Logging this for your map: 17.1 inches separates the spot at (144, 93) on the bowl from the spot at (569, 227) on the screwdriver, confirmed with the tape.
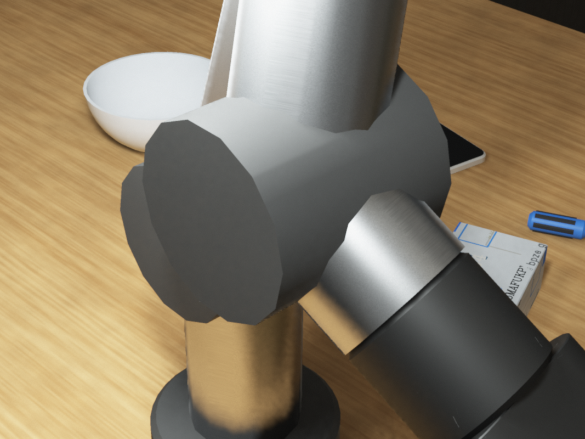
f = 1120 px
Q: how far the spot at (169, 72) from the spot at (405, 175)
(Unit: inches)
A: Around 26.2 inches.
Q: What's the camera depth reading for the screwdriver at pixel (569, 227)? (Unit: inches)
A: Around 36.5 inches.
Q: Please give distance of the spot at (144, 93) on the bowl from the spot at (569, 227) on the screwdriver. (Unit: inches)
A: 17.1 inches.
